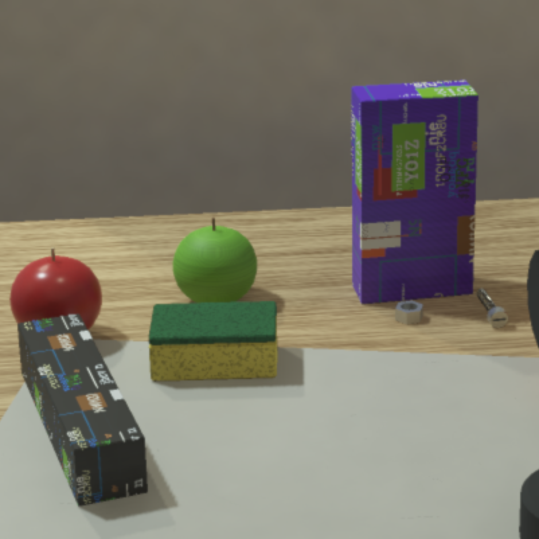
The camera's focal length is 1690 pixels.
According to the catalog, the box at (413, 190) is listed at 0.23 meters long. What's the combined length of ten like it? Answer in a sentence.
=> That would be 2.3 meters.
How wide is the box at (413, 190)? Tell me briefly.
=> 0.13 meters
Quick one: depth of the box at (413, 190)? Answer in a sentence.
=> The depth is 1.74 meters.
